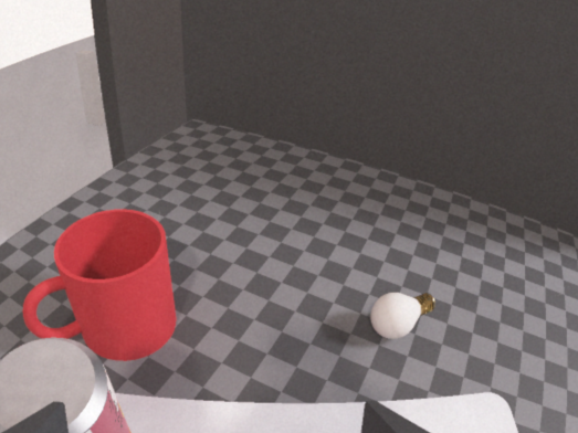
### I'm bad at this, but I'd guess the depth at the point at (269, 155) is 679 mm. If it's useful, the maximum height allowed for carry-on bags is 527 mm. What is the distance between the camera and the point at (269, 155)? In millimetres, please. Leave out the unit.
574

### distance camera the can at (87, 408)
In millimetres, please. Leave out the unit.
131

